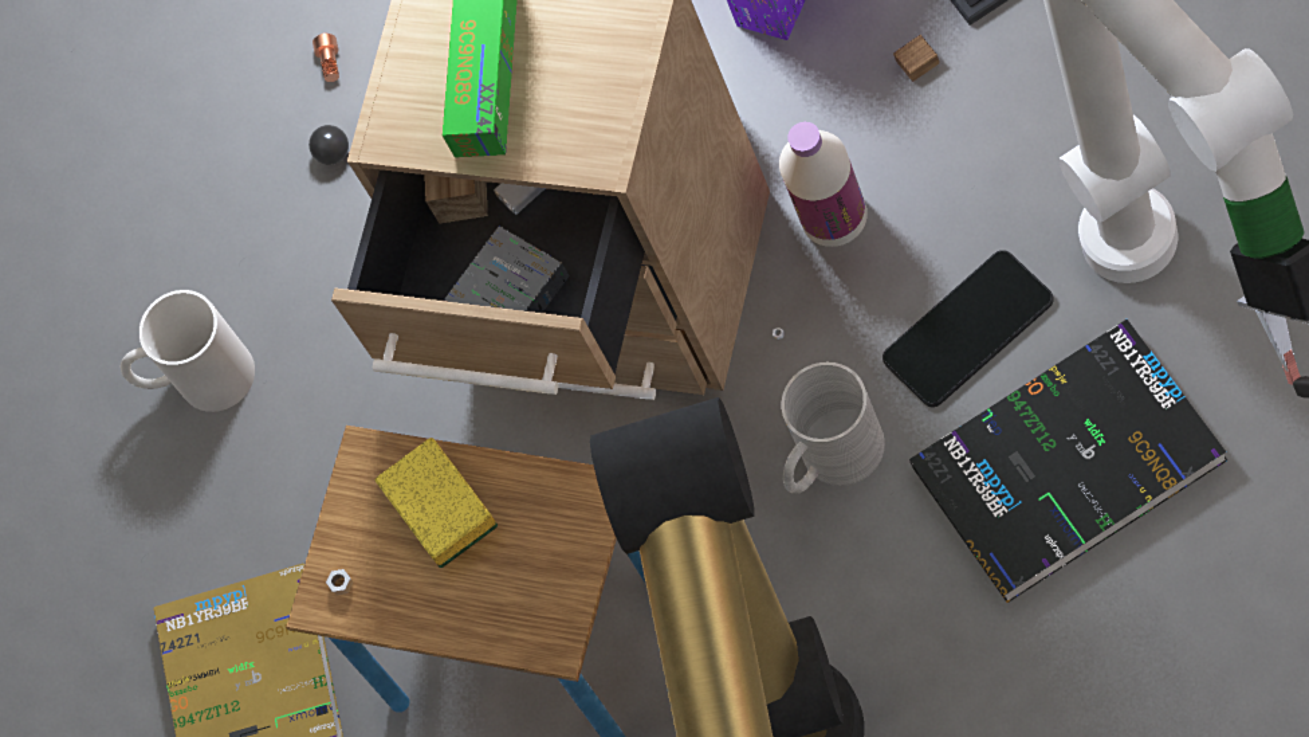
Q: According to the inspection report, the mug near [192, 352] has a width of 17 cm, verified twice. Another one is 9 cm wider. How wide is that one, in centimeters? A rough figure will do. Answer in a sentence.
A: That comes to 26 cm.
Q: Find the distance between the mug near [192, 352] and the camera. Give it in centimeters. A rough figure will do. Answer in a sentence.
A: That's 481 cm.
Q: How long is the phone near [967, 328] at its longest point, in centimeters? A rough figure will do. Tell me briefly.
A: 22 cm.
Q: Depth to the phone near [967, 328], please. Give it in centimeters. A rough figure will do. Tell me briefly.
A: Depth: 459 cm.
